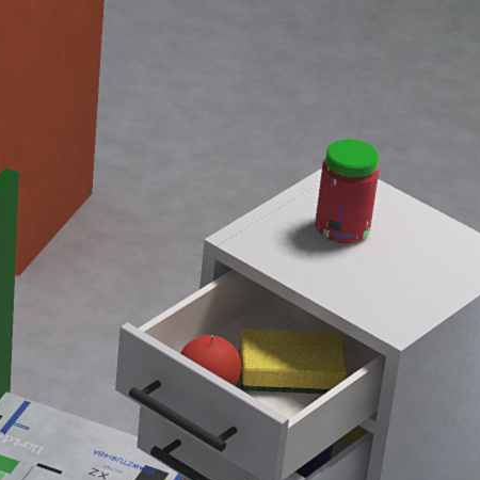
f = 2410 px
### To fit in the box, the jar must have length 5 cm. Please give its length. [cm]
11

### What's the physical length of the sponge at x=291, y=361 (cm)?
11

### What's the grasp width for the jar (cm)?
6

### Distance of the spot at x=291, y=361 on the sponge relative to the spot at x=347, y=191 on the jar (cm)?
19

